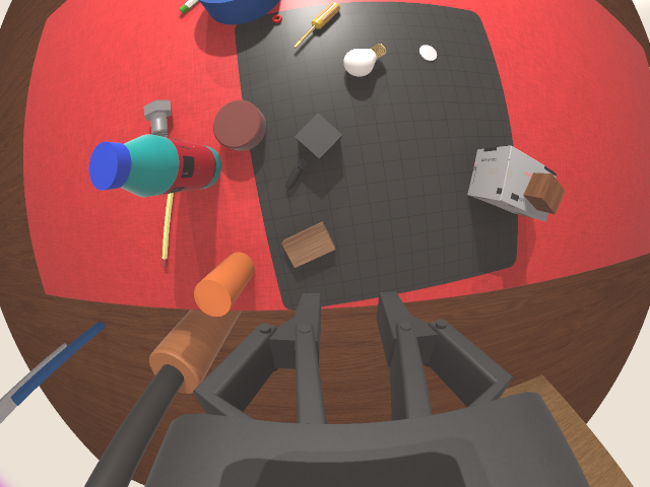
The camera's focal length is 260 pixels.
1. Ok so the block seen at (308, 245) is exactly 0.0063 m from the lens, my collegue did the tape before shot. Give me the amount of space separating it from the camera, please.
Roughly 0.256 m. The 0.0063 m figure must have the wrong number or unit.
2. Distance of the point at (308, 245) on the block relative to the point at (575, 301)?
Approximately 2.094 m.
